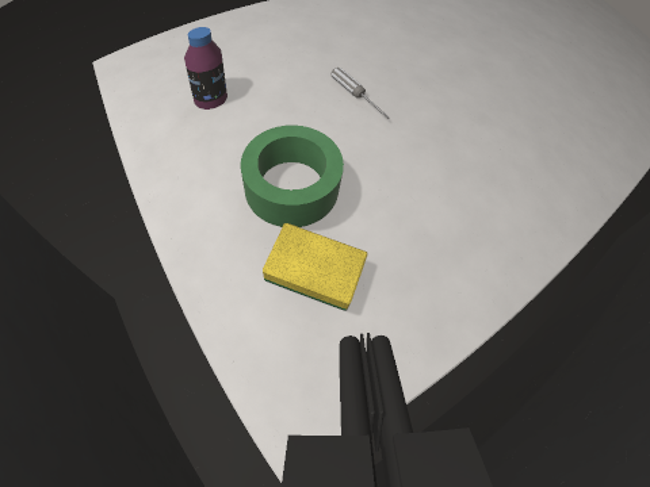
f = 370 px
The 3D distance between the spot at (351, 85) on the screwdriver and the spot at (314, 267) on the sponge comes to 298 millimetres.
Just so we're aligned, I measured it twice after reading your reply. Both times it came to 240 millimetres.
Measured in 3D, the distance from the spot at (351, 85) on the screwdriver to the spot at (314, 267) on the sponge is 240 millimetres.
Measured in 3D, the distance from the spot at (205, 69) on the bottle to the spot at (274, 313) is 258 millimetres.
